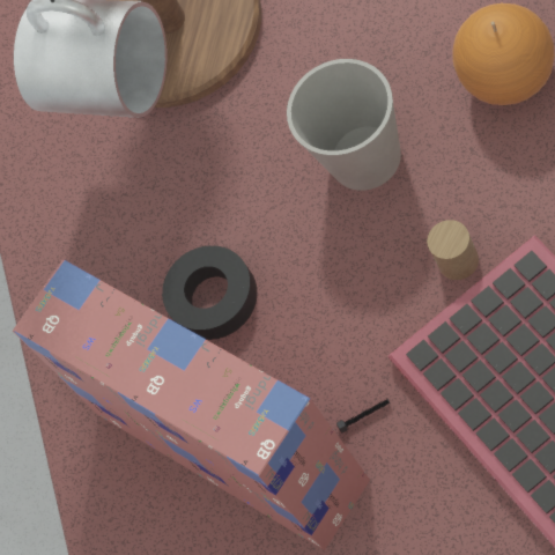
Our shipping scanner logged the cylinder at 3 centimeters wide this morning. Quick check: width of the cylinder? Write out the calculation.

True size = 3.0 cm (as stated)
There's nothing to calculate: the width is 3.0 cm.
